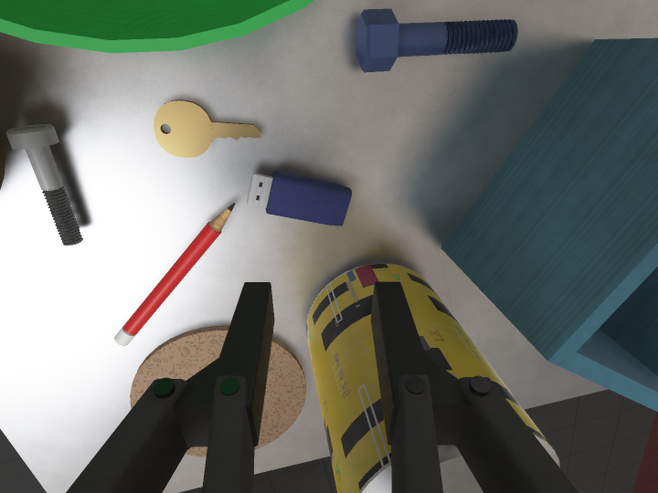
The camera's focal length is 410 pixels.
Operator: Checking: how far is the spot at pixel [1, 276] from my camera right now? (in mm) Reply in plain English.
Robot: Depth: 180 mm.
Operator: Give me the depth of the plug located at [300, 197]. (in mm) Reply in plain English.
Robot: I'd say 179 mm.
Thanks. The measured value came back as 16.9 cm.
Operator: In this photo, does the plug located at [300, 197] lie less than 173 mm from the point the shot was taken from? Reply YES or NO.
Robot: YES
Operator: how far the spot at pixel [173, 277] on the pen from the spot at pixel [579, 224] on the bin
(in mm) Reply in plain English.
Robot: I get 161 mm.
